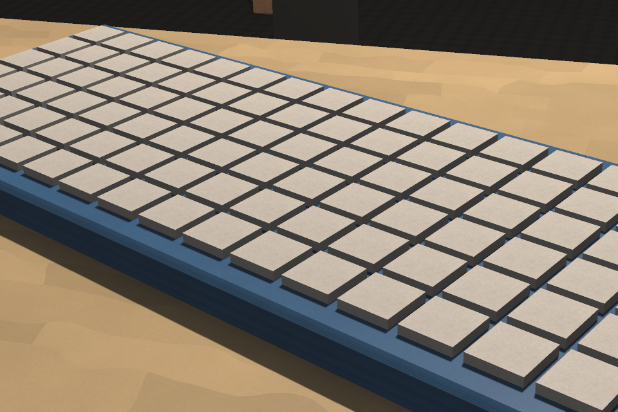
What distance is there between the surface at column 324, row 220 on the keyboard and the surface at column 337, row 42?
157.9 cm
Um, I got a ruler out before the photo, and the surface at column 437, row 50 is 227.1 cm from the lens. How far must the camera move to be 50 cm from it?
177.1 cm
